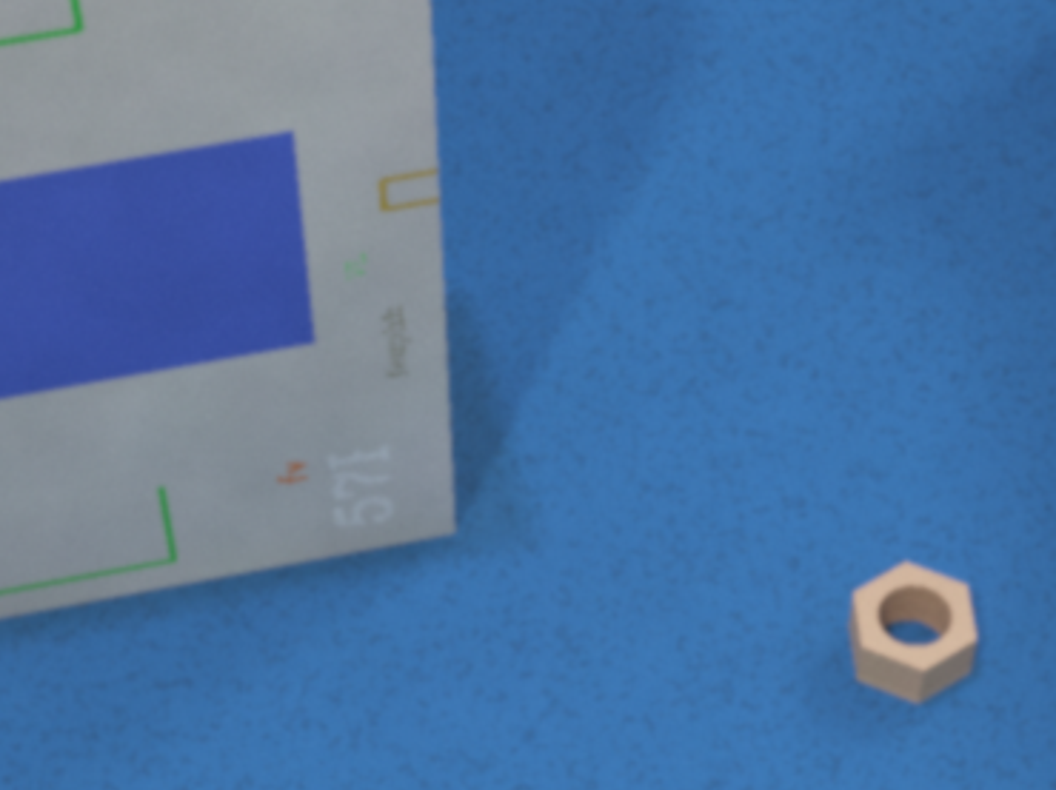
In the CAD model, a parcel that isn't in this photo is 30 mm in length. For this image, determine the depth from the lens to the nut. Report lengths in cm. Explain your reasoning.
Real size ≈ 2.9 cm
Edge pixels: (851, 609), (970, 655)
Apparent size = √((970 - 851)² + (655 - 609)²) = 128 px
Focal length ≈ 3150 px
Depth = focal length · real size / apparent size = 3150 · 2.9 / 128 = 71.4 cm
